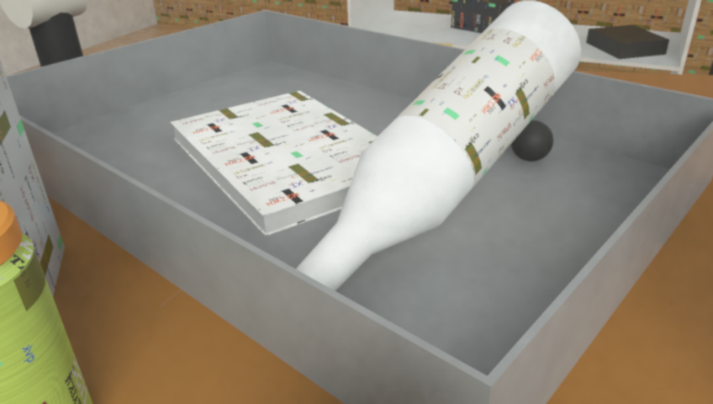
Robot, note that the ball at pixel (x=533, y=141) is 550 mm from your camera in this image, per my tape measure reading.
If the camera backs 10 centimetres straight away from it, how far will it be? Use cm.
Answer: 65 centimetres
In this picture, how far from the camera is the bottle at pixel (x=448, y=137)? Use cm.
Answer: 40.1 centimetres
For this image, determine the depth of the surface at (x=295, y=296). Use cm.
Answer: 32.2 centimetres
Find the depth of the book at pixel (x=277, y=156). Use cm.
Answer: 55.5 centimetres
